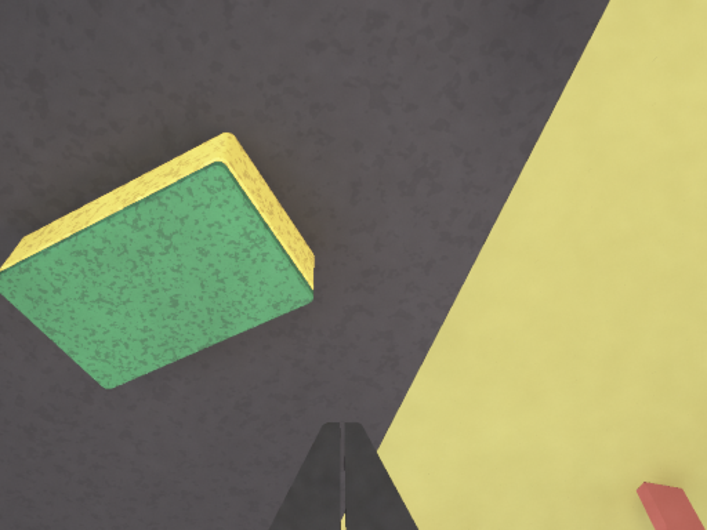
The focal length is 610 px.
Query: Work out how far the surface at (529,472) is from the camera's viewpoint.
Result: 168.7 cm.
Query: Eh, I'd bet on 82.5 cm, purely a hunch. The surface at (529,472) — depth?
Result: 168.7 cm.
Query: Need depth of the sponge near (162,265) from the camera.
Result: 24.4 cm.
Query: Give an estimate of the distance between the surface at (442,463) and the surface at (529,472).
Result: 25.5 cm.
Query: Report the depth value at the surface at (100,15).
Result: 22.1 cm.
